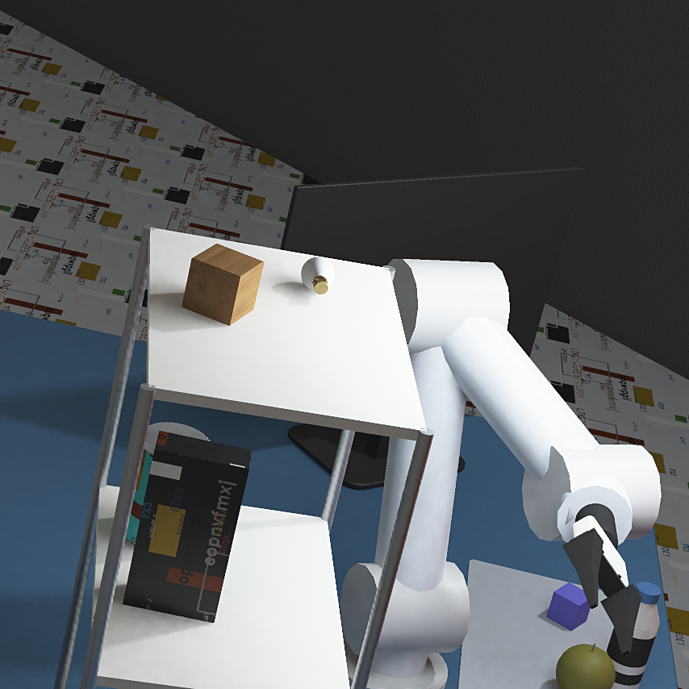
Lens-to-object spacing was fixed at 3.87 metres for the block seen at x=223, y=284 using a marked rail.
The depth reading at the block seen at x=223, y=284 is 3.87 metres.
